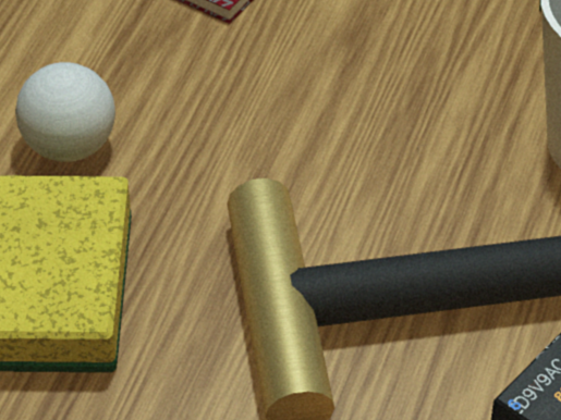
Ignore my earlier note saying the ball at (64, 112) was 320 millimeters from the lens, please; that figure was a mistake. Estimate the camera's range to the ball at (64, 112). roughly 770 millimeters
